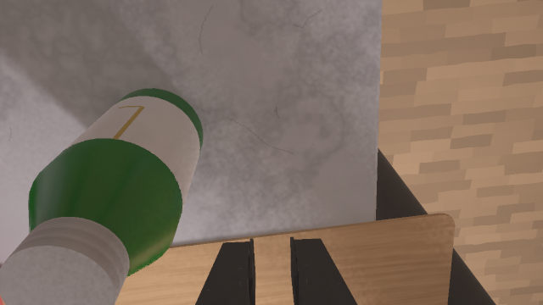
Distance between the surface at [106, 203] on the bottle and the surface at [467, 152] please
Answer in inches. 45.3 inches
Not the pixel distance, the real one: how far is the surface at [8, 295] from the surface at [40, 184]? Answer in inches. 1.4 inches
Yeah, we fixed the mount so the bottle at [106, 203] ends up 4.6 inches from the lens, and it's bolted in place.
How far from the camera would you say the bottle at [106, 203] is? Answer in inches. 4.6 inches
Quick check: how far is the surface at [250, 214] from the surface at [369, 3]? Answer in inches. 5.3 inches
